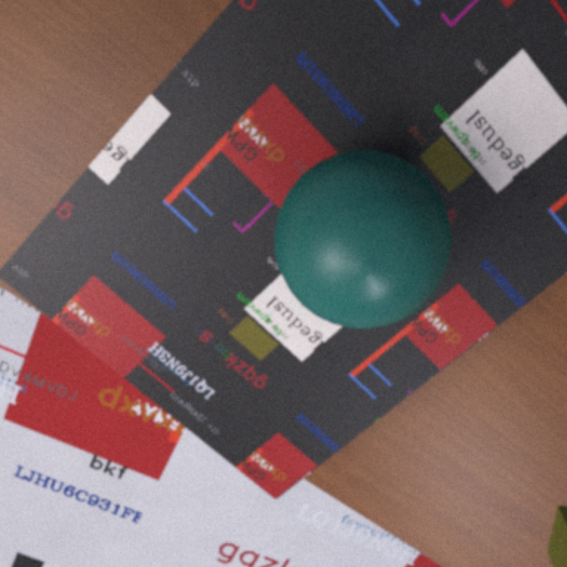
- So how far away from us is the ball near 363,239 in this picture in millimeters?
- About 172 mm.
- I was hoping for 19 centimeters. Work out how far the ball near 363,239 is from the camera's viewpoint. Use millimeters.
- 172 mm from the camera.
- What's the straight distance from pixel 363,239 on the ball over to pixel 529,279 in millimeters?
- approx 92 mm
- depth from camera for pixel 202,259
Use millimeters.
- It's about 237 mm away.
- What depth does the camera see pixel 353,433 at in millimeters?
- Close to 259 mm.
